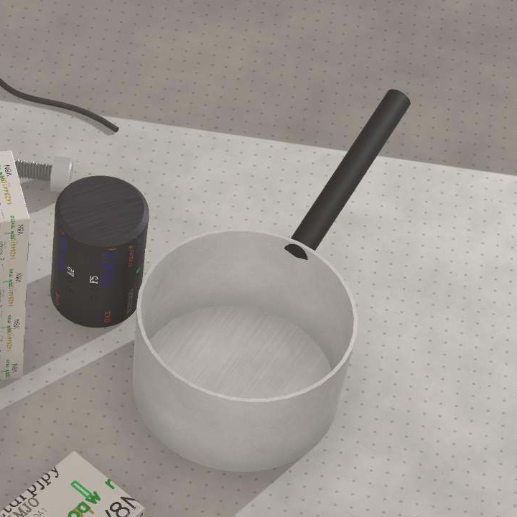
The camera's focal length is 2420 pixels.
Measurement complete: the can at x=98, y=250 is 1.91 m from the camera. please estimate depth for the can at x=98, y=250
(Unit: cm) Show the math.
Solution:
Depth ≈ 191.0 cm (your figure)
There's nothing to calculate: the depth is 191.0 cm.
